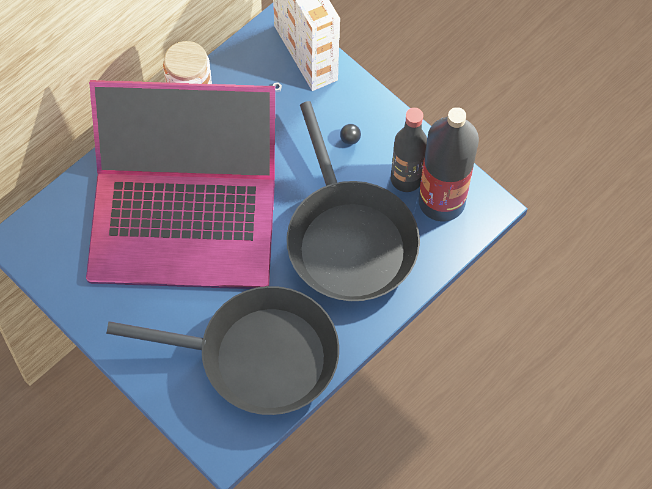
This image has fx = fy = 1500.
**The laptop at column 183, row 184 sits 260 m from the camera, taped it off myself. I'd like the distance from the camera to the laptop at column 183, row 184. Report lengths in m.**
I think there's been a mix-up: it looks like 2.78 m, not 260 m.

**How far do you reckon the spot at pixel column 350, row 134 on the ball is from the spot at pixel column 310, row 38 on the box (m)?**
0.2 m

